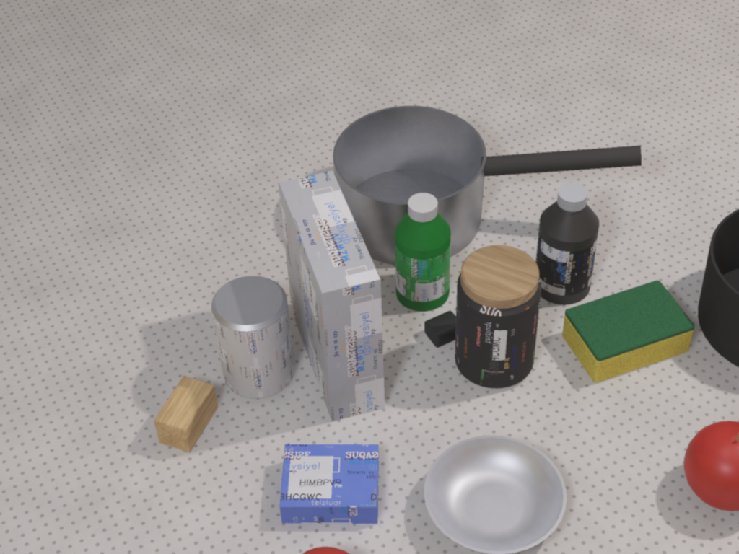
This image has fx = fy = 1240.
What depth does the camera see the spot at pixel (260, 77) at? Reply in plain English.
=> 1.642 m.
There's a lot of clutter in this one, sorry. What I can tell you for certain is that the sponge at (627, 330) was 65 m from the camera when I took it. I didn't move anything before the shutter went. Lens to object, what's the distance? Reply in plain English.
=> That 65 m doesn't fit this picture. I'd estimate 1.258 m.
